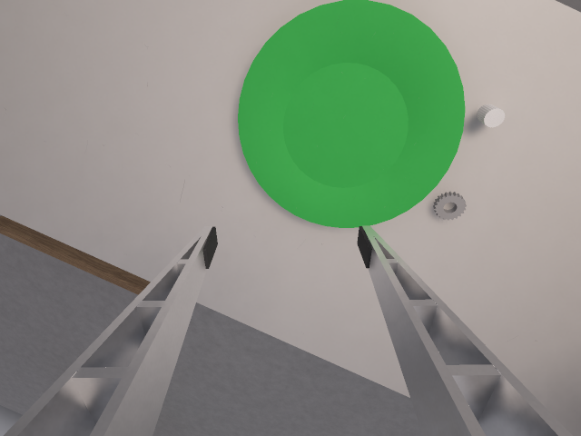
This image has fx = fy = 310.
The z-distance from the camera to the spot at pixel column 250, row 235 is 17 inches.
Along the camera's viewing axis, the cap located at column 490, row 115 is 11 inches out.
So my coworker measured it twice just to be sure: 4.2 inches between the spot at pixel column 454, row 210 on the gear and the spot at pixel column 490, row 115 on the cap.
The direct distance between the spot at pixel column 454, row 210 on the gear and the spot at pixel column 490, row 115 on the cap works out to 4.2 inches.
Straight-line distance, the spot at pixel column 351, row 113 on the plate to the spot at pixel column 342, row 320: 12 inches.
